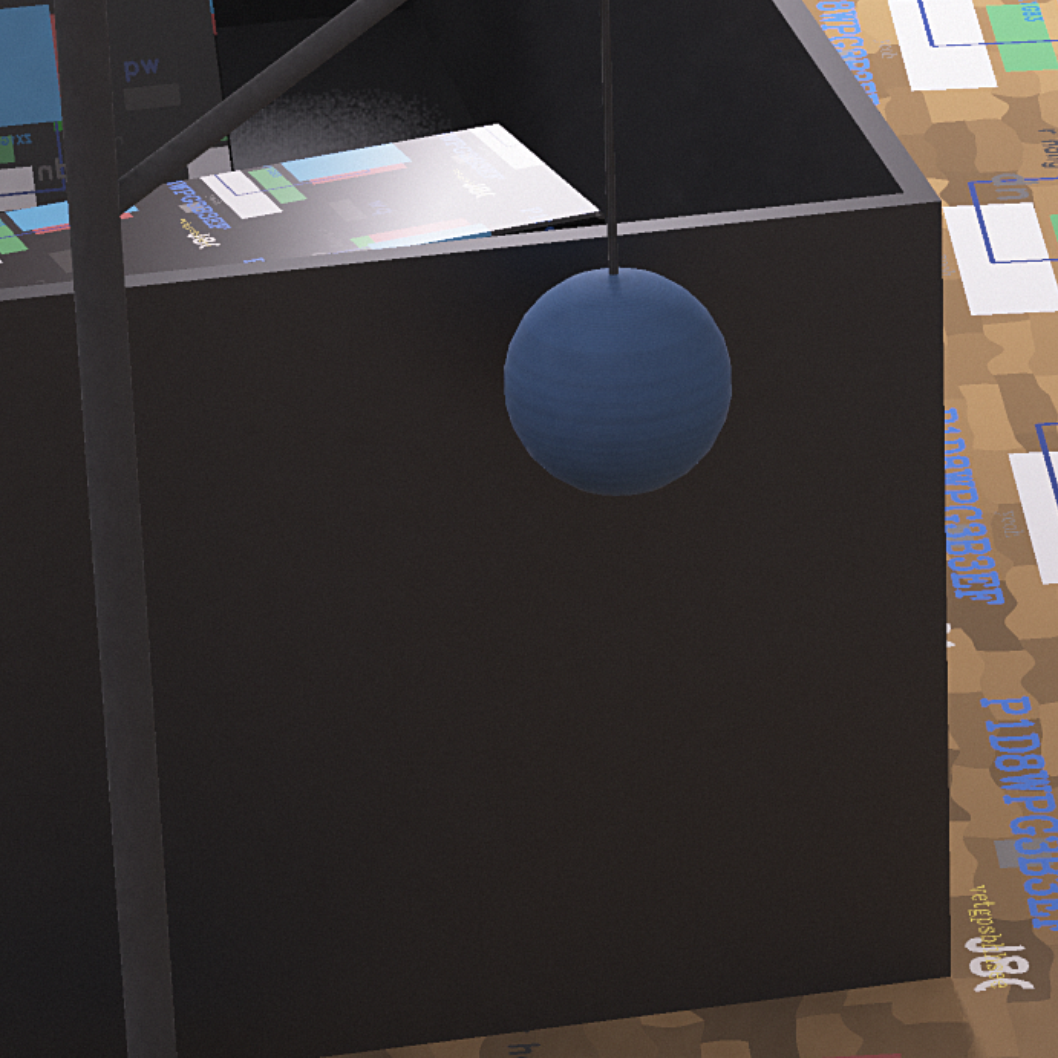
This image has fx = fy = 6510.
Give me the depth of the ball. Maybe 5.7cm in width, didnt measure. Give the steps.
Real size ≈ 4.2 cm
Endpoints: (504, 382), (731, 382)
Apparent size = 731 - 504 = 227 px
Depth = focal length × real size / apparent size = 6510 × 4.2 / 227 = 120.4 cm
